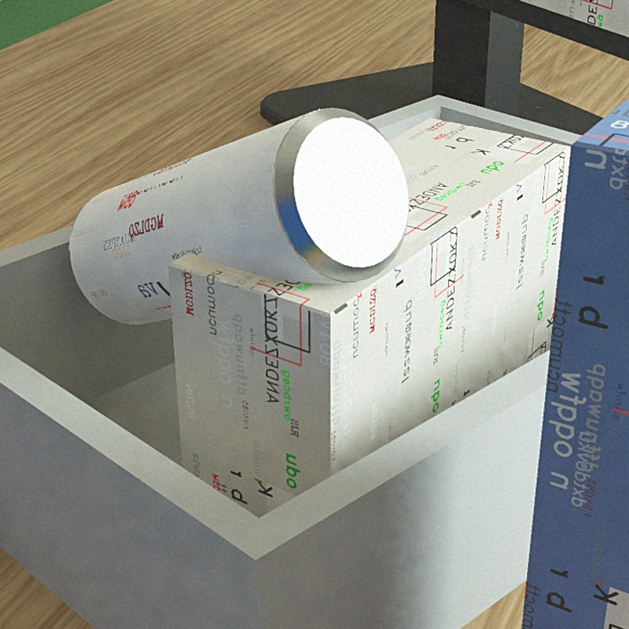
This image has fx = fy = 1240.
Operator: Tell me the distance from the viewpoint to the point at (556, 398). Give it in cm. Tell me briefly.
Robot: The camera is 29 cm from the point at (556, 398).
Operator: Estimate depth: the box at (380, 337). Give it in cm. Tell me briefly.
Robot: Maybe 39 cm.
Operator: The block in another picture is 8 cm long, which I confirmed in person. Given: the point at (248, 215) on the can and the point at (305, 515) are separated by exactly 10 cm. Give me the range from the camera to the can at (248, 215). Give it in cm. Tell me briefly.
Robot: Depth: 37 cm.
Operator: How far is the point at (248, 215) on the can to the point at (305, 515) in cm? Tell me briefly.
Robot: Straight line: 10 cm.
